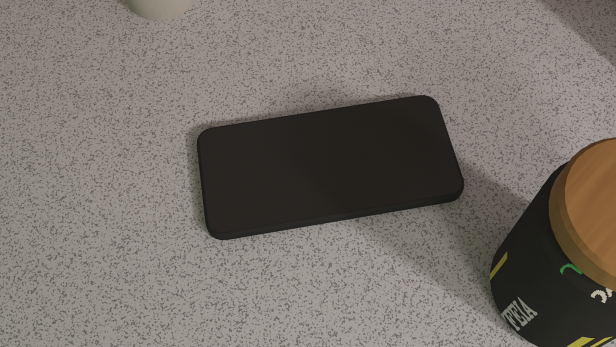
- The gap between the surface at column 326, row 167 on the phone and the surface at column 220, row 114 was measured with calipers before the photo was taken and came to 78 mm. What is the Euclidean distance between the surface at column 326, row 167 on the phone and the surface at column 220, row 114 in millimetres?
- 78 mm
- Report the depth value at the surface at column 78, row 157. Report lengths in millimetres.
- 377 mm
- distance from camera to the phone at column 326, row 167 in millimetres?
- 362 mm
